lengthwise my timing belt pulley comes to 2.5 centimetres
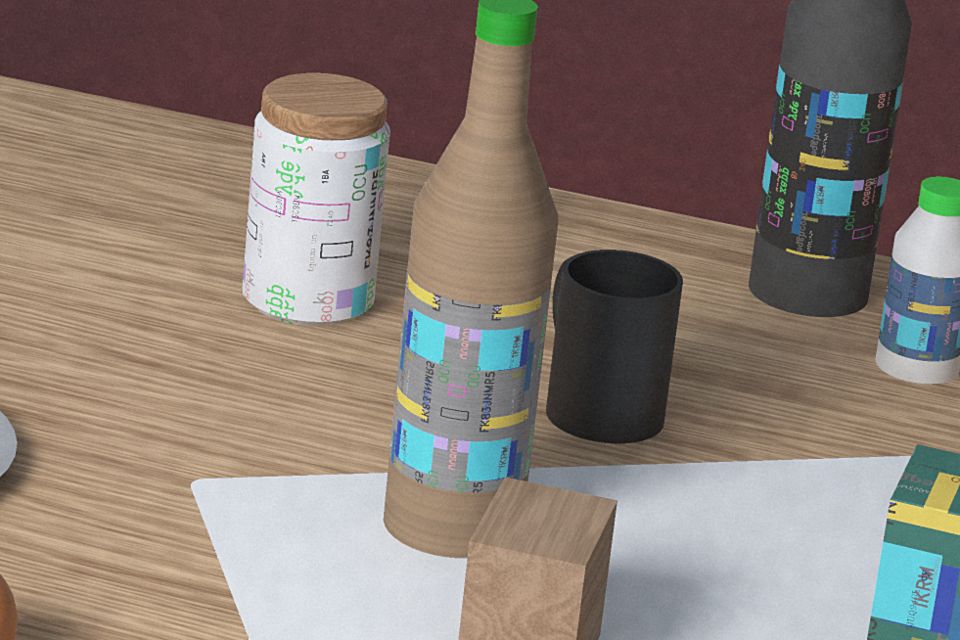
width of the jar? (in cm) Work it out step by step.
Depth ≈ 210.9 cm
Edges: (250, 194), (383, 204)
Size in pixels = √((383 - 250)² + (204 - 194)²) = 133 px
Focal length ≈ 3510 px
True size = depth × size in pixels / focal length = 210.9 × 133 / 3510 = 8.0 cm
